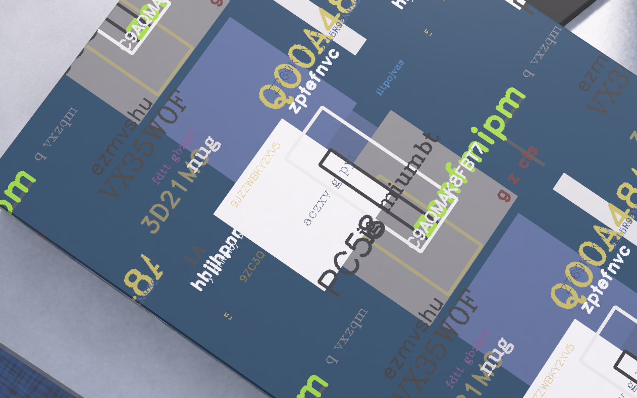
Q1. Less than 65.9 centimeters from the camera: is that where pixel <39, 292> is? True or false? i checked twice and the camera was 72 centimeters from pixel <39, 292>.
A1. False.

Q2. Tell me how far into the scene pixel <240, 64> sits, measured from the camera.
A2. The camera is 68 centimeters from pixel <240, 64>.

